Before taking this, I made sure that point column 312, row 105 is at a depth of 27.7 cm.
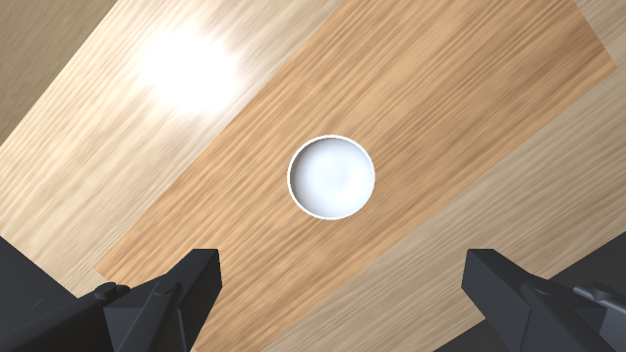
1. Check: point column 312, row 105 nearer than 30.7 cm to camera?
yep
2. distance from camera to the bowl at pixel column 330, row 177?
around 29.2 cm
